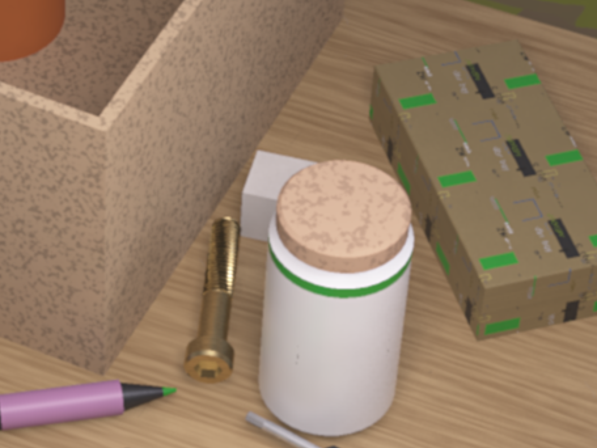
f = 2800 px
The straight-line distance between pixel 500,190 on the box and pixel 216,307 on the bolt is 0.5 ft.
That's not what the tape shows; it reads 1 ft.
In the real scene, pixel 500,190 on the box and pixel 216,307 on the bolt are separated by 1 ft, point to point.
